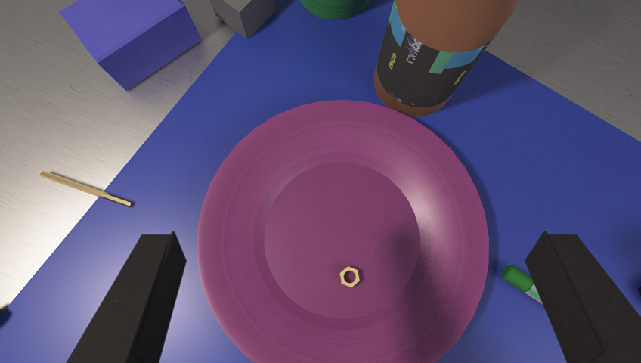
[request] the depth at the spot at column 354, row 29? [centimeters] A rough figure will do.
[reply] 26 centimetres
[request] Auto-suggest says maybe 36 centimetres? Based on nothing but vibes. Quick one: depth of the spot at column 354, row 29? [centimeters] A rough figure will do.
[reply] 26 centimetres
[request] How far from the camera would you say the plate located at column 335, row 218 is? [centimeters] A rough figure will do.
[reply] 23 centimetres
